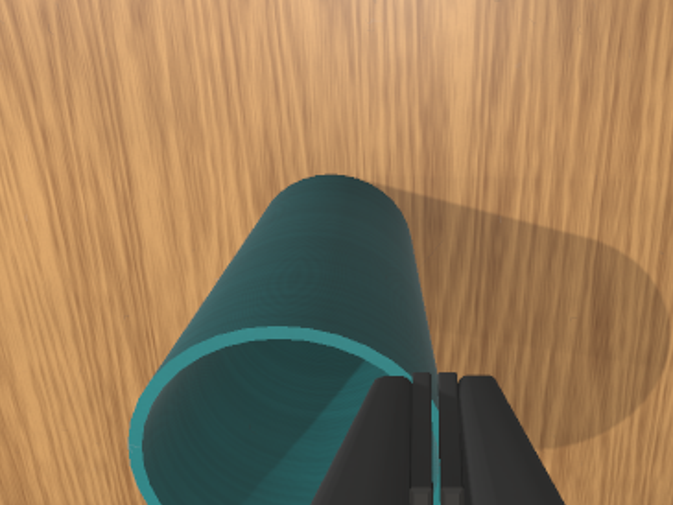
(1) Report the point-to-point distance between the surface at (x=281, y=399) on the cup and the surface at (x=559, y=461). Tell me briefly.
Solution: Around 12.4 cm, point to point.
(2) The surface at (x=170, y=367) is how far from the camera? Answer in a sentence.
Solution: It's roughly 19.1 cm from the lens.
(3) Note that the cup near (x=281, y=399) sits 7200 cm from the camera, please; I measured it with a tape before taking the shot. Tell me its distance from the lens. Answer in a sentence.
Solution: It looks closer to 26.4 cm, so I'd double-check that 7200 cm.
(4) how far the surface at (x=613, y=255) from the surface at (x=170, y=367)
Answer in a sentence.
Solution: It's about 16.1 cm.
